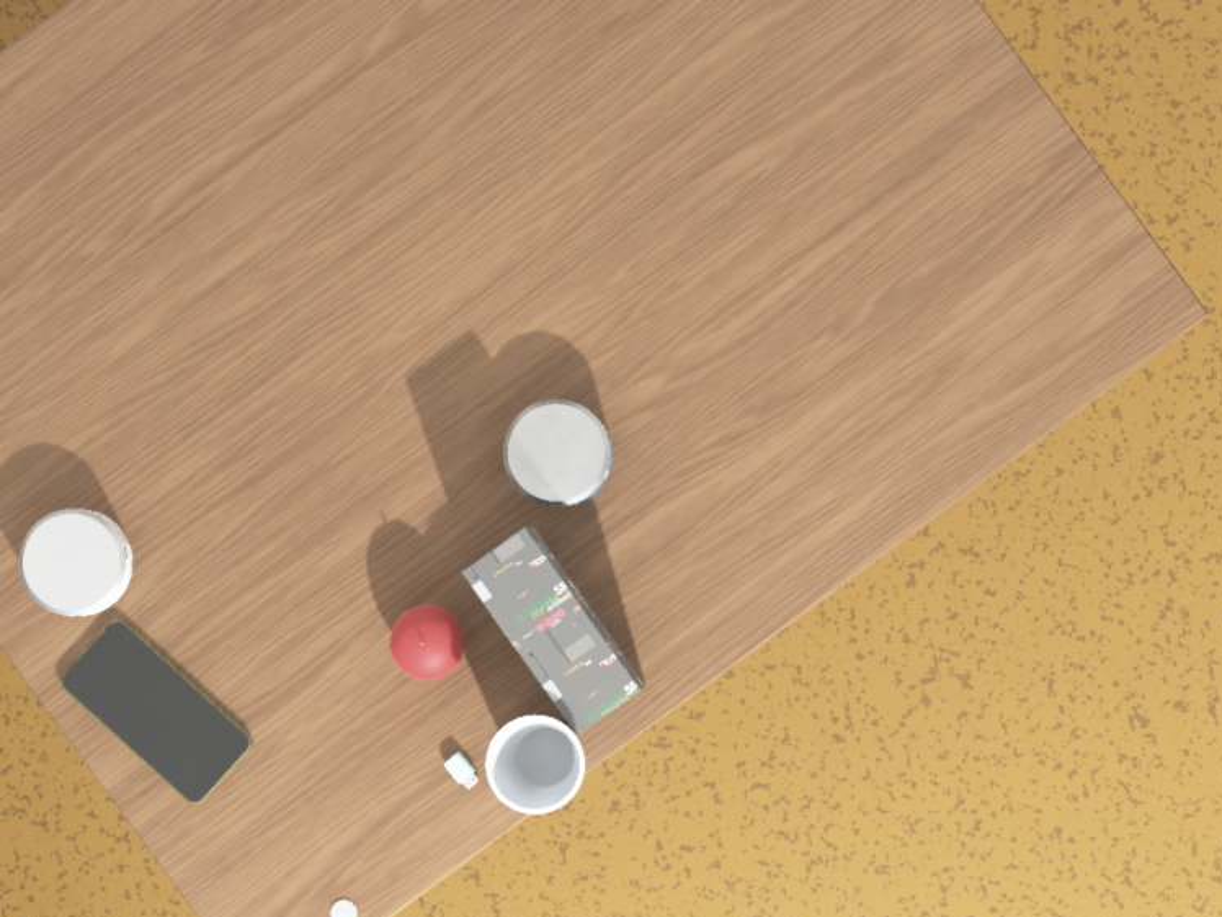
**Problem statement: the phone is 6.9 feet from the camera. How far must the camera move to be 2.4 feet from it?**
4.5 feet

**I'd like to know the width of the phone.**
About 0.2 feet

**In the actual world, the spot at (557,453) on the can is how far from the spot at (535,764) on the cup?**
About 0.7 feet

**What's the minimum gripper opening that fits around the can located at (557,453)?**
About 0.2 feet

